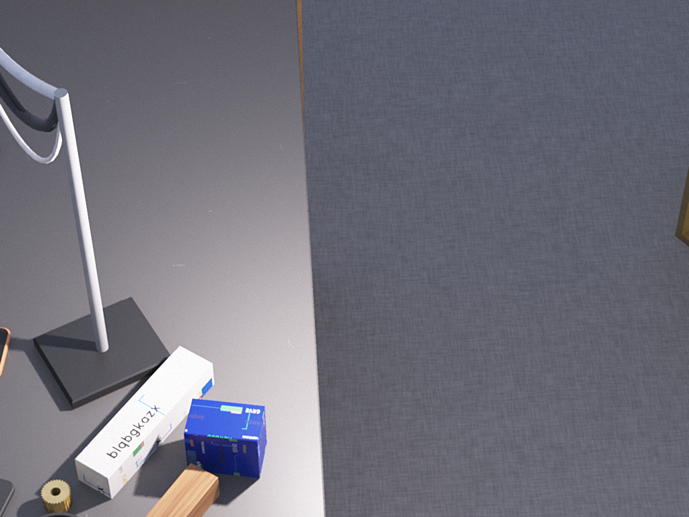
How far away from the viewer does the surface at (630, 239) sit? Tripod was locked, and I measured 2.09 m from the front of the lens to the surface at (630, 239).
2.09 m

